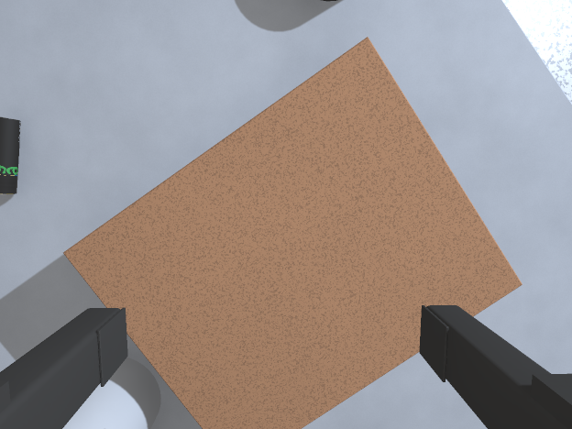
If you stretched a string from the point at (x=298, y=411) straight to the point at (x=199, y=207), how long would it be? approx. 14.1 cm
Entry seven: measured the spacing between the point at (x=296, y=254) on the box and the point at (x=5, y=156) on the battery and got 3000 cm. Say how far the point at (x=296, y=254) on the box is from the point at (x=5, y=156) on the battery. I think there's been a mix-up: it looks like 20.1 cm, not 3000 cm.
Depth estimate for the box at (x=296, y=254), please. approx. 20.9 cm
